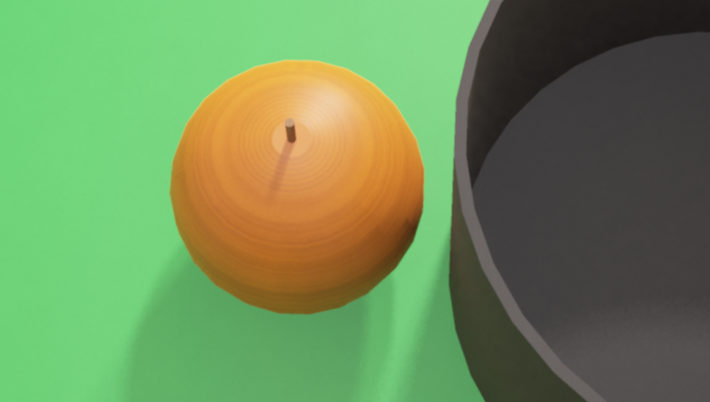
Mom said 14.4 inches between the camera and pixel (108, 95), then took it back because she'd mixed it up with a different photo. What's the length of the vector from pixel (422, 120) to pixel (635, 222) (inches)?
2.9 inches

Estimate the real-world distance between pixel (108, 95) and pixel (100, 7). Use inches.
1.2 inches

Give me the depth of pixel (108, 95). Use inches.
19.2 inches

